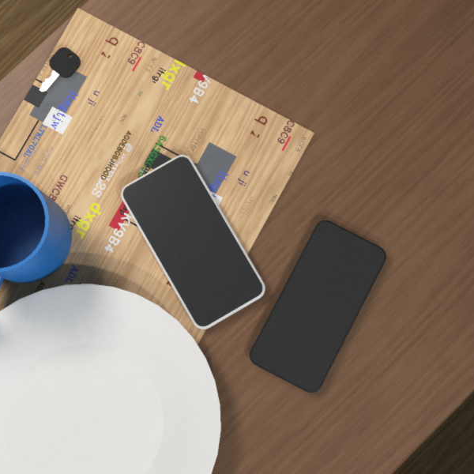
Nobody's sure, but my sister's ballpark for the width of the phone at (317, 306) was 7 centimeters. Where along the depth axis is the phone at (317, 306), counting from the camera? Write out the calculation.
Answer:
Physical size ≈ 7.1 cm
Edges: (283, 288), (353, 324)
Size in the image = √((353 − 283)² + (324 − 288)²) = 79 px
Focal length ≈ 1110 px
Depth = focal length × physical size / size in the image = 1110 × 7.1 / 79 = 99.8 cm
